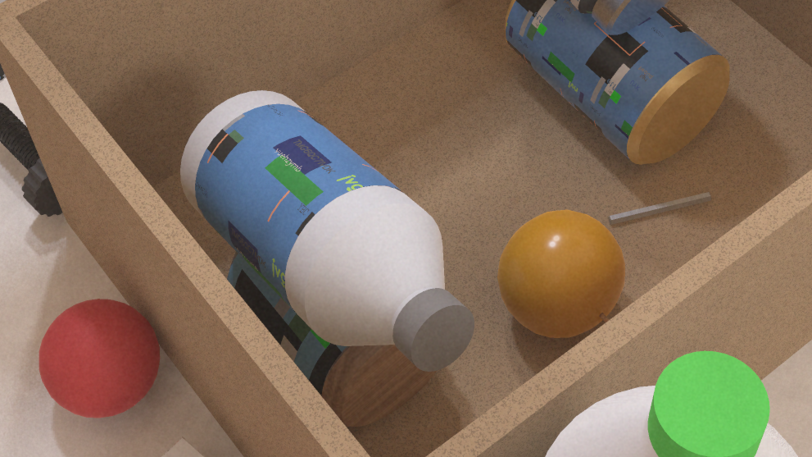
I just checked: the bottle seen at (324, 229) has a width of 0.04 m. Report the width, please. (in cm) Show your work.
True size = 4.0 cm (your figure)
No estimate is needed, so the answer is 4.0 cm.
